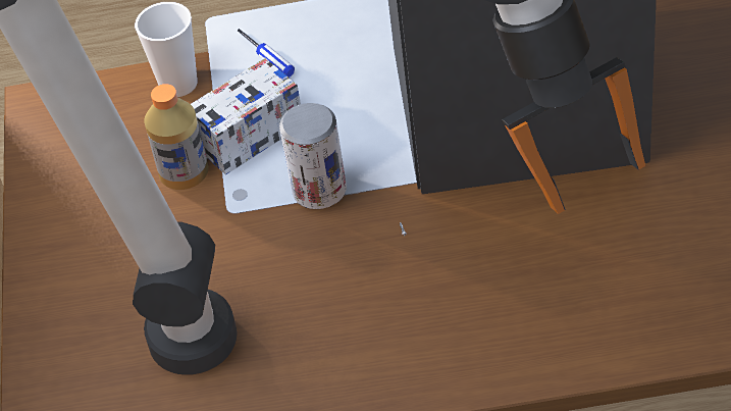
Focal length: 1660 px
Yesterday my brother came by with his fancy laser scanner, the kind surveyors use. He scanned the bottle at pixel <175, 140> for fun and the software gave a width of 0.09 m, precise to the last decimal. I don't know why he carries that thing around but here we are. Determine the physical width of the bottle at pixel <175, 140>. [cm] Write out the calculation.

Real size ~ 9.0 cm (given)
No estimate is needed, so the answer is 9.0 cm.
